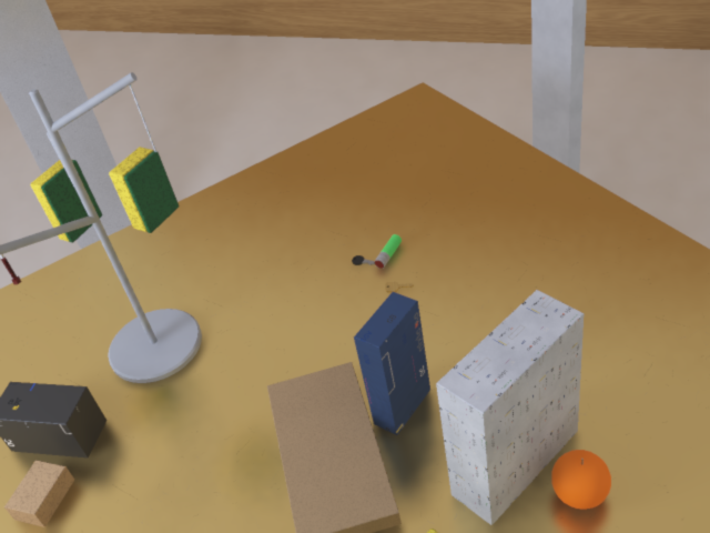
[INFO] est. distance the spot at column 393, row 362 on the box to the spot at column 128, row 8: 308 cm
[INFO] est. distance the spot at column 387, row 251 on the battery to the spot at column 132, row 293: 40 cm
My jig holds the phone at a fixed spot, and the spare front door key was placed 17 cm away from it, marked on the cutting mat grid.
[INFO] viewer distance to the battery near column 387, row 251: 128 cm
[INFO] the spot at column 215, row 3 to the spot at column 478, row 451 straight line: 295 cm
